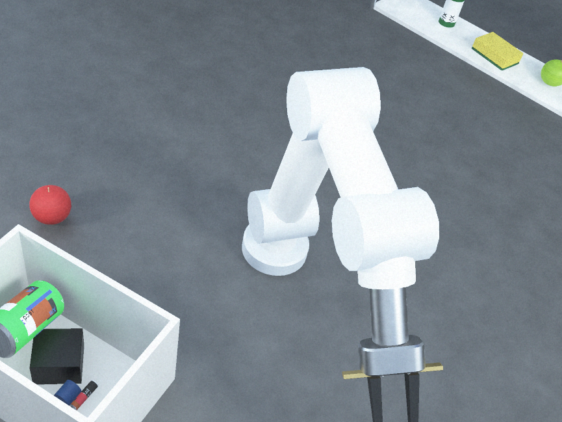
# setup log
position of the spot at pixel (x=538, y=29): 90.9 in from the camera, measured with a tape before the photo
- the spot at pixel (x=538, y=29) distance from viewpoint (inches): 90.9
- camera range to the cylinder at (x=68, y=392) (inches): 45.7
